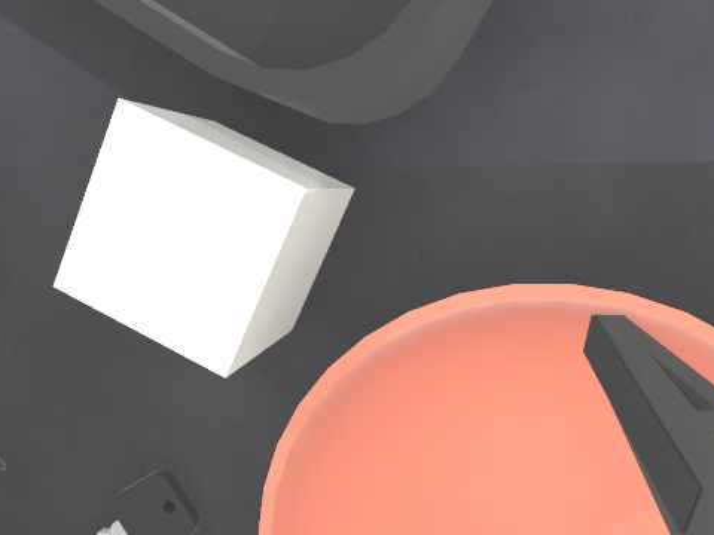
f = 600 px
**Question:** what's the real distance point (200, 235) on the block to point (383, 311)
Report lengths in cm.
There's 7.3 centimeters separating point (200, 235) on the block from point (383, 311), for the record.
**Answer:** 7.3

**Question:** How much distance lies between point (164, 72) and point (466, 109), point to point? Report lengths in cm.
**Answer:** 10.5

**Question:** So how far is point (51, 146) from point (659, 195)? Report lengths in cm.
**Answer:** 21

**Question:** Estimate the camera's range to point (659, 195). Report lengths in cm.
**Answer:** 18

